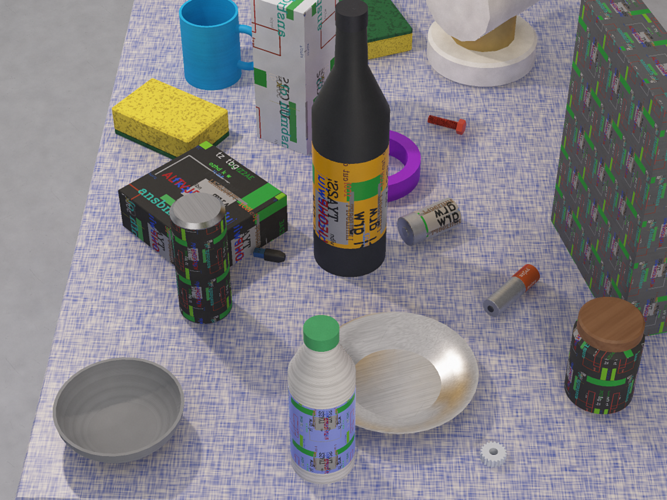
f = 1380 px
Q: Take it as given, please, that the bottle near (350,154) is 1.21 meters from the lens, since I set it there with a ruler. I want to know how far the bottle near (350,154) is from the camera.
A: 1.21 meters
